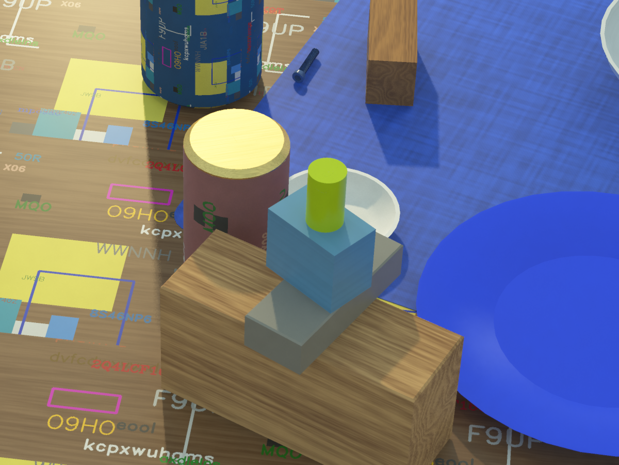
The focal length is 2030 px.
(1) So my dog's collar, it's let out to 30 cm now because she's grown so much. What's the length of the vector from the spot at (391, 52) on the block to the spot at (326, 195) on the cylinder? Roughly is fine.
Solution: Somewhere around 36 cm.
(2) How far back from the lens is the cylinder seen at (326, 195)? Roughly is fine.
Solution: Approximately 112 cm.
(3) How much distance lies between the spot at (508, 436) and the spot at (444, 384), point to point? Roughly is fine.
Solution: About 8 cm, straight-line.
